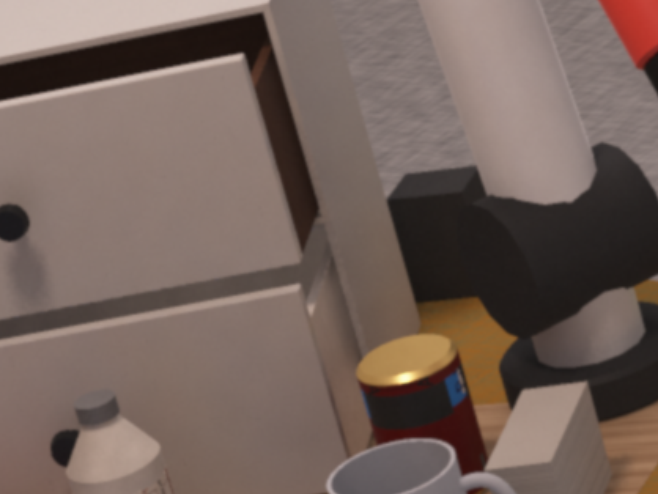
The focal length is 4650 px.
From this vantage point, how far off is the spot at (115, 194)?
10.9 feet.
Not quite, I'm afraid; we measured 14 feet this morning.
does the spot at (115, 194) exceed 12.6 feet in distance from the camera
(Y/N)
Y.
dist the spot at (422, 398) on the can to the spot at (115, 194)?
1.1 feet.
